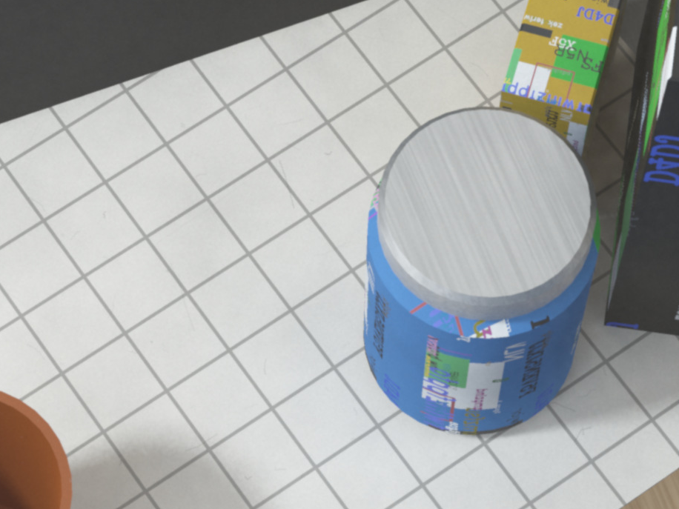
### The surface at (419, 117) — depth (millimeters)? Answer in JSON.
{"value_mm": 926}

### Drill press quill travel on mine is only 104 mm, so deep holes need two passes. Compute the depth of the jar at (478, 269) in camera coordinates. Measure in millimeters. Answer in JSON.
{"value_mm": 784}

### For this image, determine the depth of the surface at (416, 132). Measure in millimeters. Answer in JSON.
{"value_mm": 802}

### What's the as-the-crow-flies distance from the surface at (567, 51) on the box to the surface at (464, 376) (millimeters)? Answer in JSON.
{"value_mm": 105}

